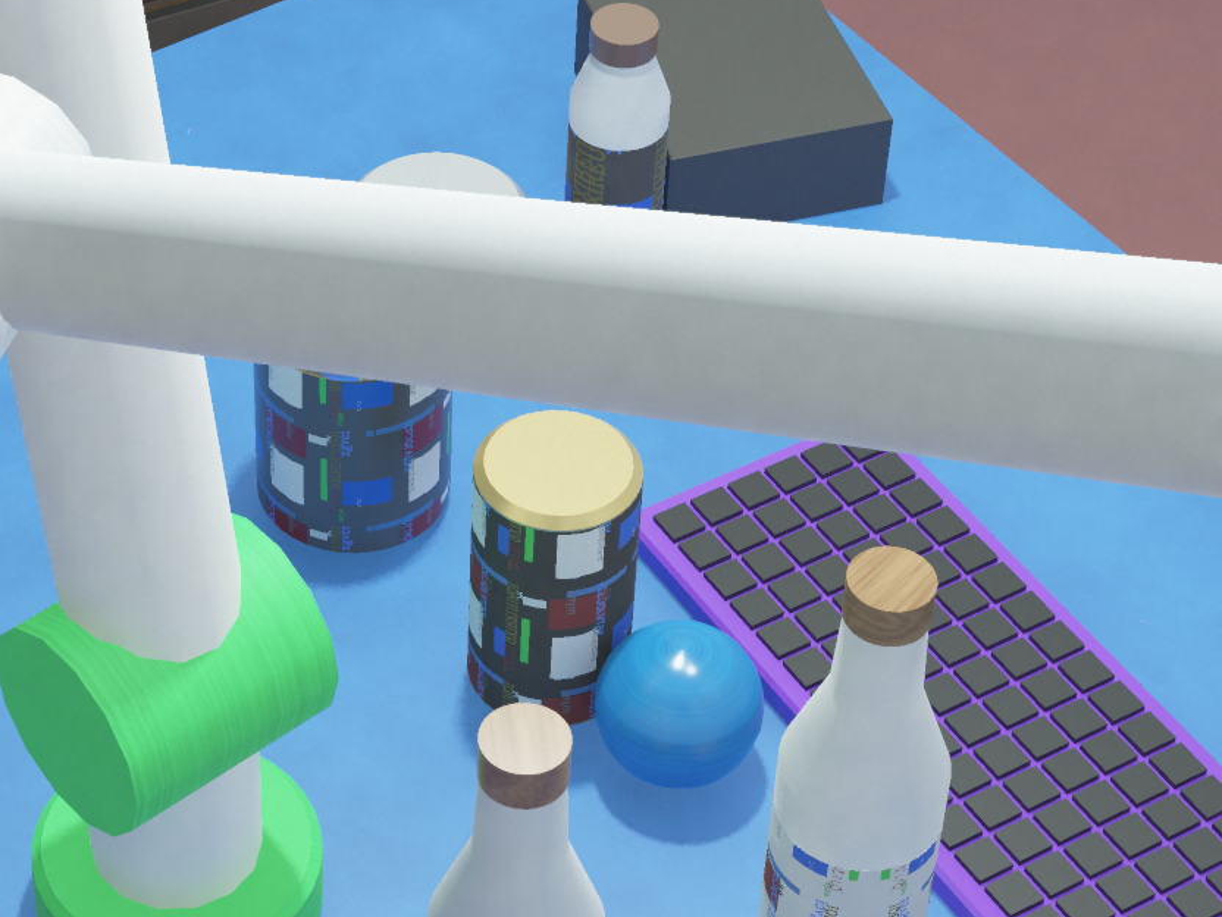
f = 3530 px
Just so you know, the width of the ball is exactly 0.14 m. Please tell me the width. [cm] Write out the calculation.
Real size ≈ 14.0 cm (your figure)
So the width is 14.0 cm.
